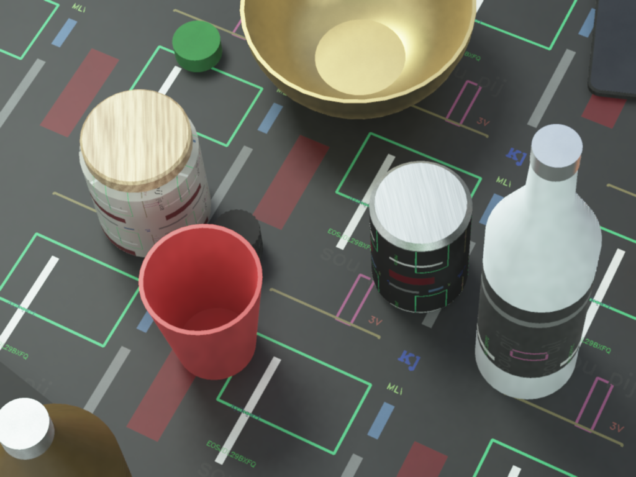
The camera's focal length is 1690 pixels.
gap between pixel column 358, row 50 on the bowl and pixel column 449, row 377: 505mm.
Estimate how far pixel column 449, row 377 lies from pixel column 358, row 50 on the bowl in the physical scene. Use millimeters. 505mm
